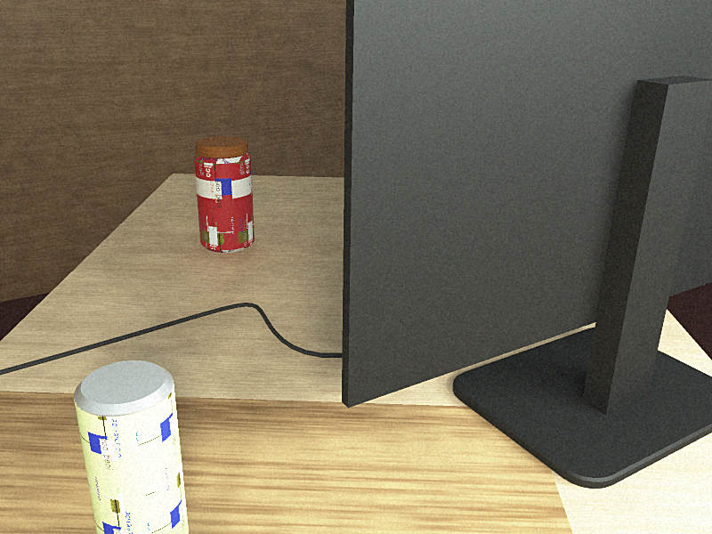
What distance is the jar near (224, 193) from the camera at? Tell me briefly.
0.882 metres or so.

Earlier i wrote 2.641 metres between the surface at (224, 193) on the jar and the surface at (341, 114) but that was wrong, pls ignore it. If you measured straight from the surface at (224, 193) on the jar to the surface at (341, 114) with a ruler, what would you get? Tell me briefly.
~2.607 metres

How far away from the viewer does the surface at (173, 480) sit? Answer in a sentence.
The camera is 0.397 metres from the surface at (173, 480).

